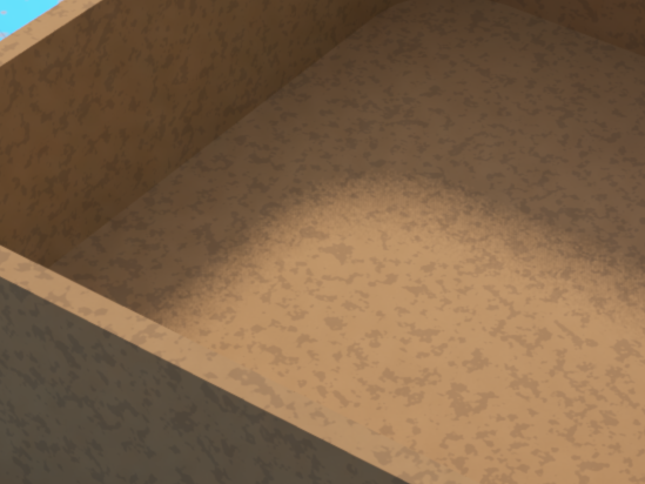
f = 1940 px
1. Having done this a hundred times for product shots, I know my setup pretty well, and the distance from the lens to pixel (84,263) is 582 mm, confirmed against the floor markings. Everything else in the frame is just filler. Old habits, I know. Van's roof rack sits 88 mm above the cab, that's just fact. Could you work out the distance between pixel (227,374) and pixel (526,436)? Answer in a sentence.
I get 126 mm.
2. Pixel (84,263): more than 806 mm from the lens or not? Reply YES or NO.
NO
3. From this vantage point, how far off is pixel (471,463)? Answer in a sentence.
It's 519 mm away.
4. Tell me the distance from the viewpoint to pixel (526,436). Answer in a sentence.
The camera is 528 mm from pixel (526,436).
